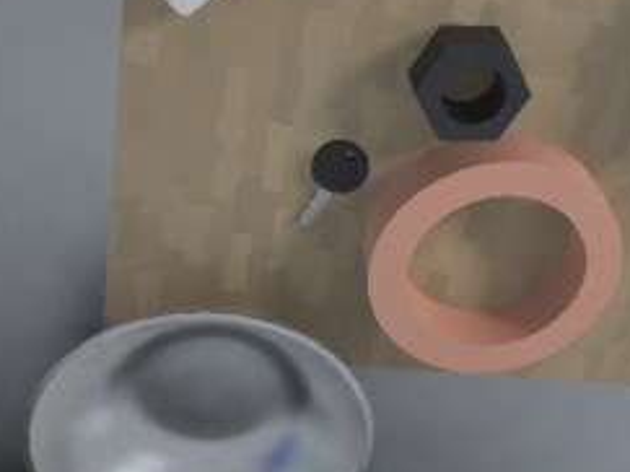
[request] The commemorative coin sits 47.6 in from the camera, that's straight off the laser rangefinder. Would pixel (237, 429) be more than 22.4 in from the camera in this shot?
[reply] No.
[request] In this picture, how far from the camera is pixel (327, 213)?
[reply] About 14.3 in.
